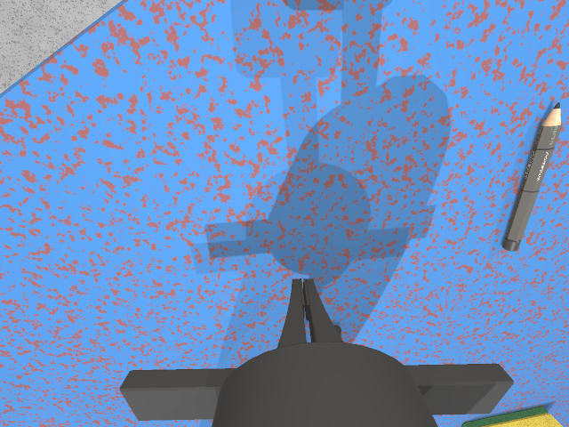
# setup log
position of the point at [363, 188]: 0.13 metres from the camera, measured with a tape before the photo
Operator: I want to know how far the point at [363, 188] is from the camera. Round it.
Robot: 0.13 metres.
